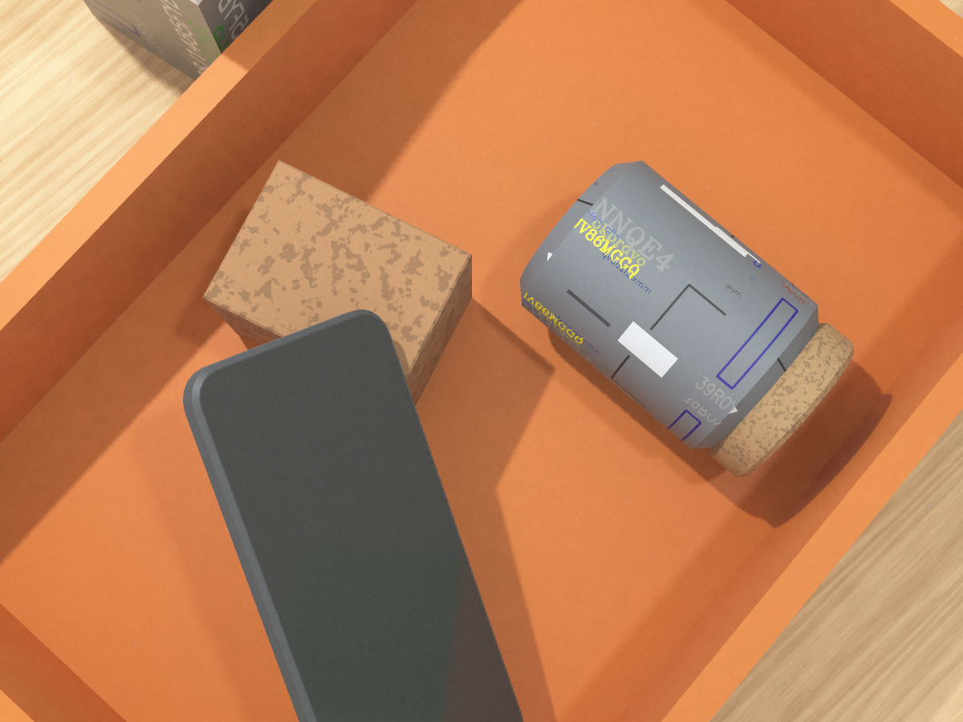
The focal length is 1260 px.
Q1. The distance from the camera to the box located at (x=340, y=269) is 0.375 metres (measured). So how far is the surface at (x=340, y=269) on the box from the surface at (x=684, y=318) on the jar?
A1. About 0.103 metres

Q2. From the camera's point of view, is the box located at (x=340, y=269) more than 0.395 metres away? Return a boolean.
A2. False

